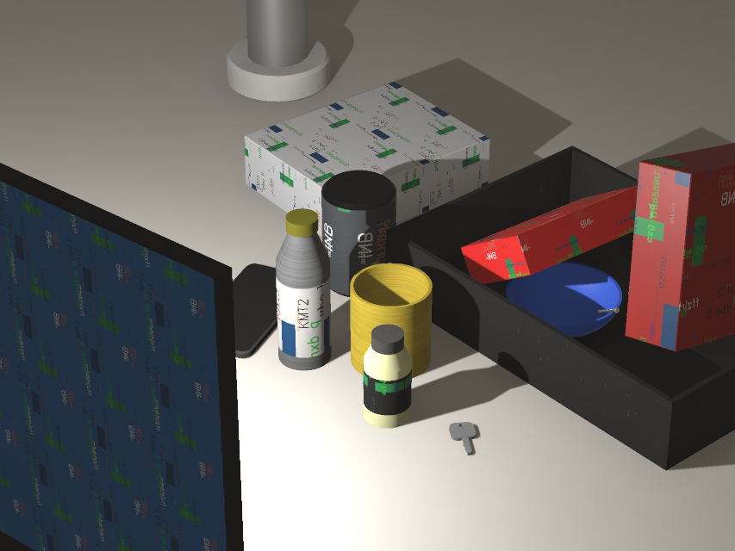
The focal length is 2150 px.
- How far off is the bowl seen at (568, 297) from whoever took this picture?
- 213 cm
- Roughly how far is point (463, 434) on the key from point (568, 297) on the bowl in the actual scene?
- 24 cm
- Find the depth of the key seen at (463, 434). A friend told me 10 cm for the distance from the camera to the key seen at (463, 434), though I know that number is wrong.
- 196 cm
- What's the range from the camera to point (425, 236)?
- 215 cm
